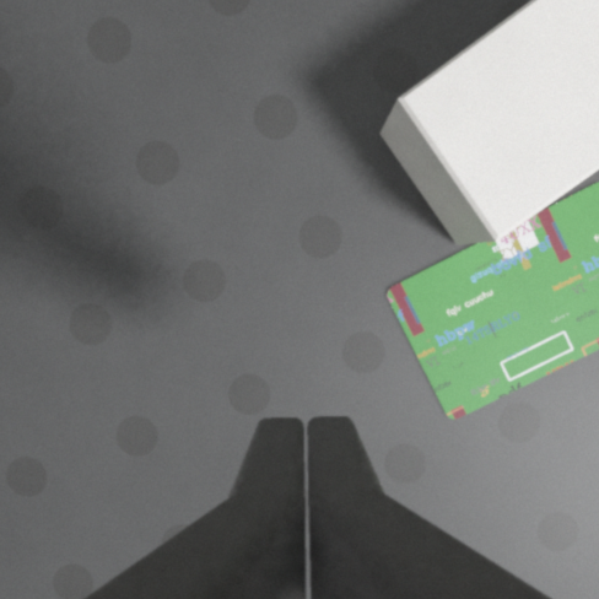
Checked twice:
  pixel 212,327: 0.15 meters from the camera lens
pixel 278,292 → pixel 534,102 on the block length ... 0.09 meters
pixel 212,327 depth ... 0.15 meters
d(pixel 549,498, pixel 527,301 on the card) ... 0.07 meters
